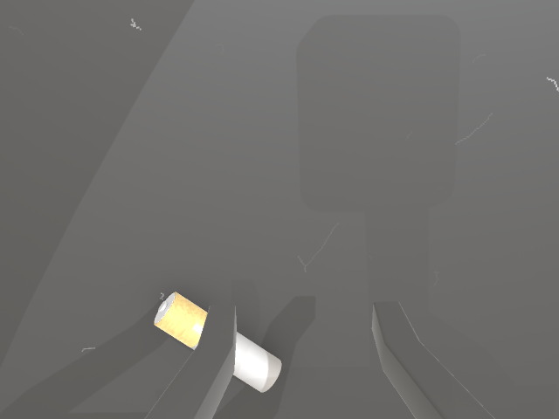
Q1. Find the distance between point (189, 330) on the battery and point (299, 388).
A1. 58 mm.

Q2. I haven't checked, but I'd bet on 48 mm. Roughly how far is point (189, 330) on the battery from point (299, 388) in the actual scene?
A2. 58 mm.

